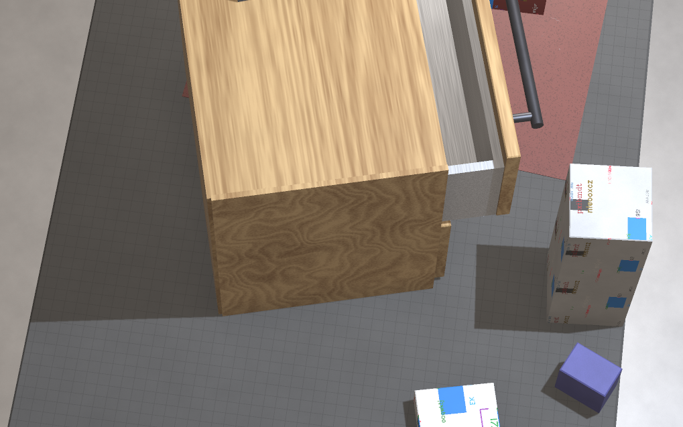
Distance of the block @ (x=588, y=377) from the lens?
Somewhere near 202 cm.
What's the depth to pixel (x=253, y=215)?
Approximately 189 cm.
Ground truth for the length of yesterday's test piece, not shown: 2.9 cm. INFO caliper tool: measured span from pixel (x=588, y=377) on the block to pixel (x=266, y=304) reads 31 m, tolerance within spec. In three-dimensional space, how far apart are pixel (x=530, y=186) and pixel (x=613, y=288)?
My estimate is 18 cm.
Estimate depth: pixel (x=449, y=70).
The camera is 204 cm from pixel (x=449, y=70).
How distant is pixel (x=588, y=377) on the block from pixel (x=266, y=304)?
I think there's been a mix-up: it looks like 31 cm, not 31 m.
